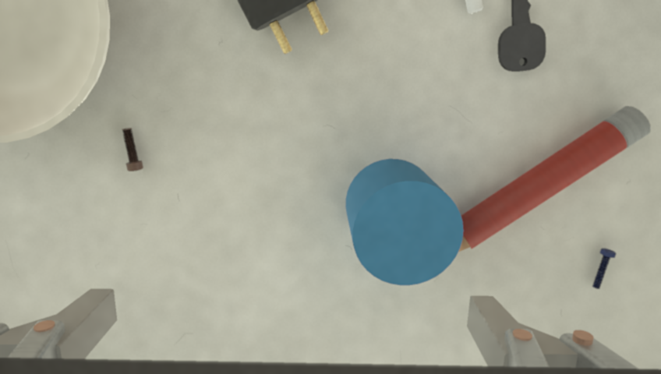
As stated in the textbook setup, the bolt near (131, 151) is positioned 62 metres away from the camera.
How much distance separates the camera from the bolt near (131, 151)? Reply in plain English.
62 metres can't be right. It looks like about 0.229 metres.
